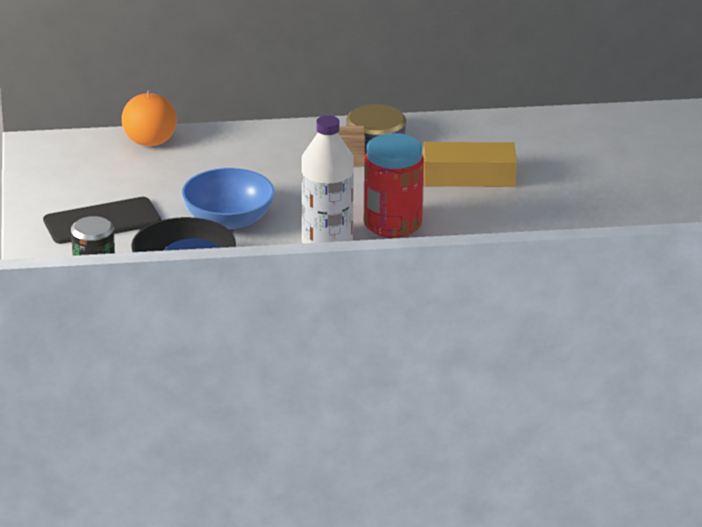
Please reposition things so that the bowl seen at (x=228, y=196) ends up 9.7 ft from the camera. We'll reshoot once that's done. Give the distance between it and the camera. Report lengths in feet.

Approx. 11 ft.

